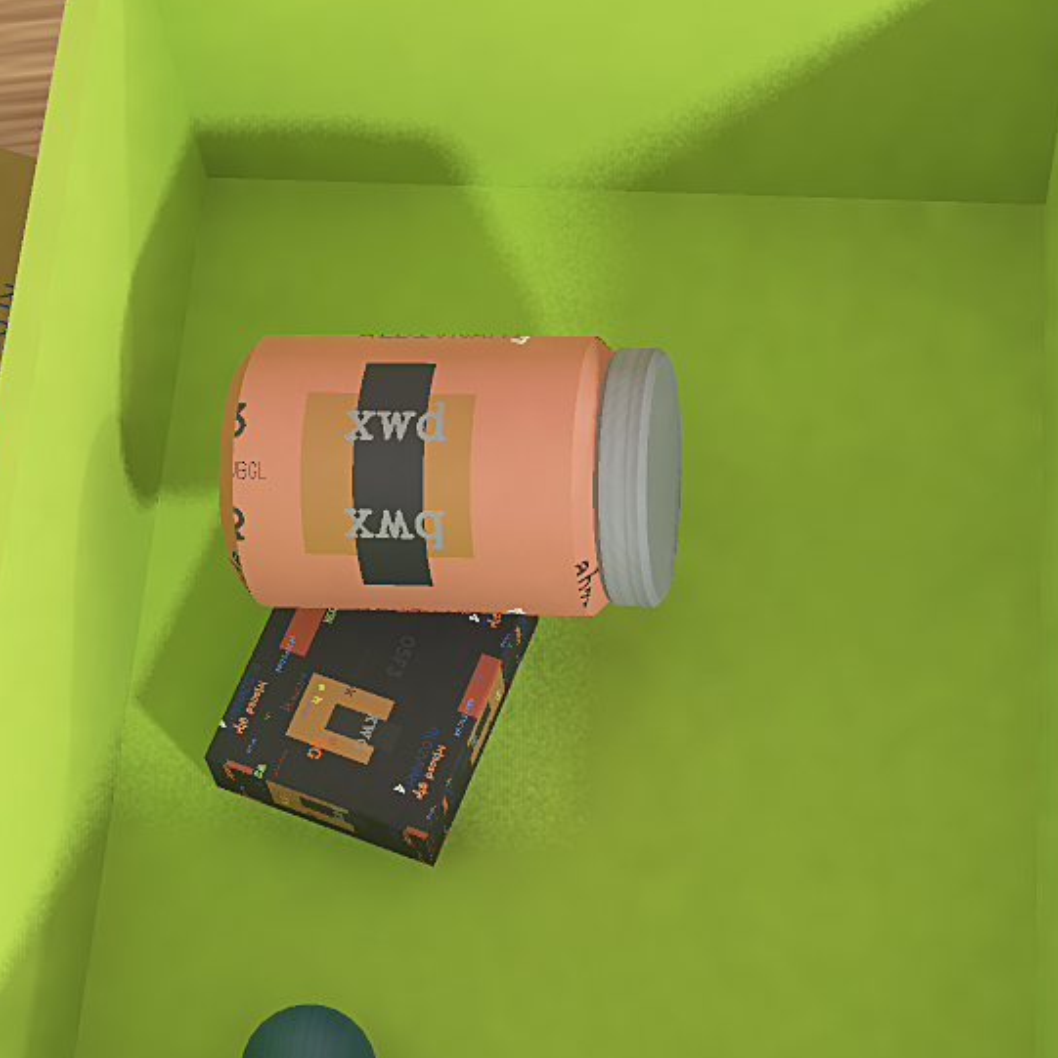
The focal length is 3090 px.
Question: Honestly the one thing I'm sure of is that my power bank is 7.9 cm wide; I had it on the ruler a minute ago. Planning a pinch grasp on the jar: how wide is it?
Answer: Around 8 cm

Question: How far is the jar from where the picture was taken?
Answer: Around 87 cm

